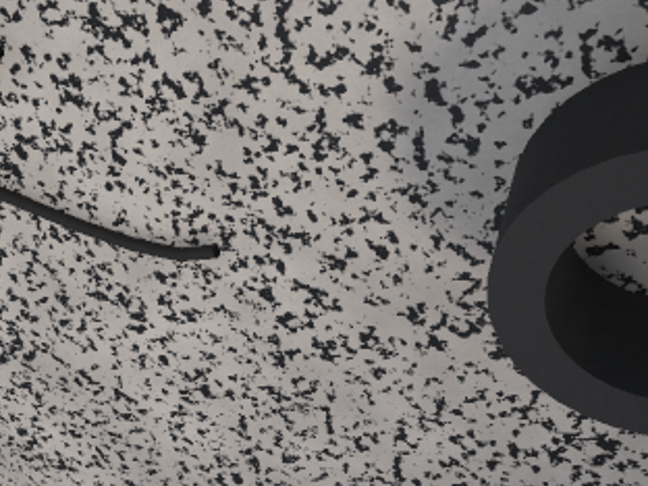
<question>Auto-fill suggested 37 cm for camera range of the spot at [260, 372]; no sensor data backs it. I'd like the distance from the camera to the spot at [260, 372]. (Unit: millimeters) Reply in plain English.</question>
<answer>Estimated at 433 millimeters.</answer>
